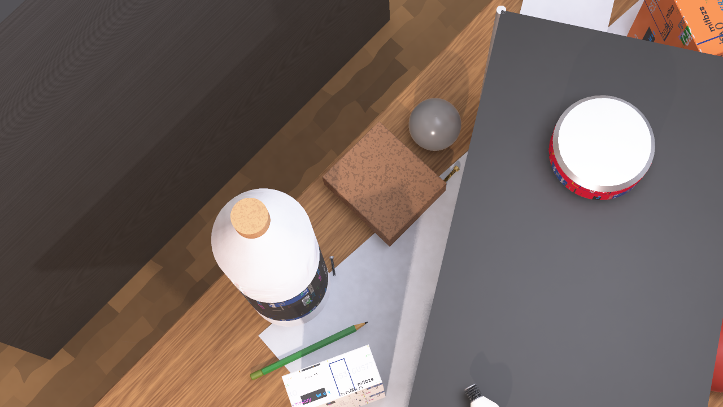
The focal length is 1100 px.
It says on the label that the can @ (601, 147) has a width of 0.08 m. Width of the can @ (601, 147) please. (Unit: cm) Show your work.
True span ≈ 8.0 cm (your figure)
Answer: 8.0 cm
